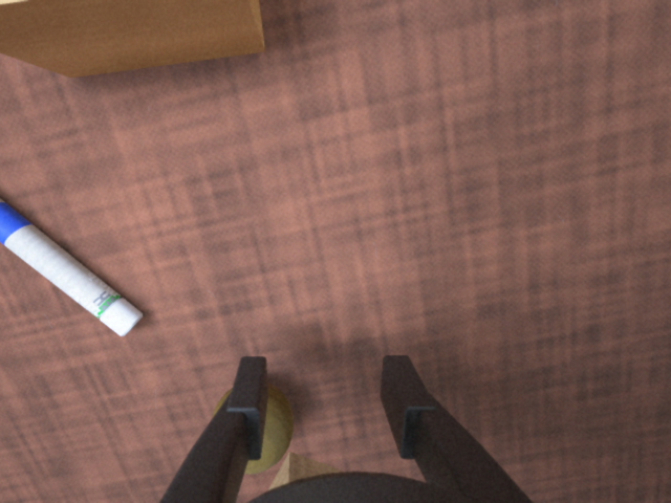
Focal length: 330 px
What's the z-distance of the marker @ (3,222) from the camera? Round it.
12 cm
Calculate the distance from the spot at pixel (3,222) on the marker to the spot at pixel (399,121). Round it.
18 cm
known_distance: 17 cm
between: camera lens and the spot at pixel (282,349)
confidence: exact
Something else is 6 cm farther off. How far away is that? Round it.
23 cm
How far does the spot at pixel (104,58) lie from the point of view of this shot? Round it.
11 cm
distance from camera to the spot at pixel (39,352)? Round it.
16 cm
